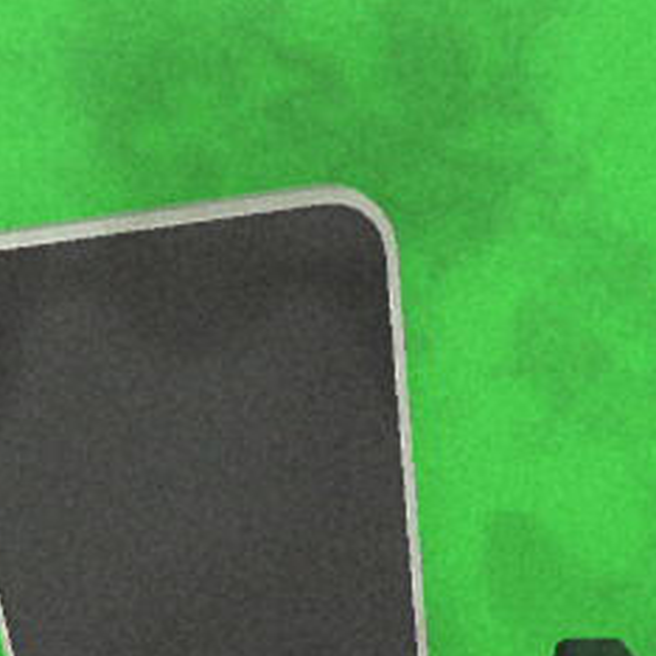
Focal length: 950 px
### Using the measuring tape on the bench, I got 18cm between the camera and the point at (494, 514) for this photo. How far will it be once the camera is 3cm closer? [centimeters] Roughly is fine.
It works out to 15cm.

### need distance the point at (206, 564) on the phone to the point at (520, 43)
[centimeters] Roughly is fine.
10cm

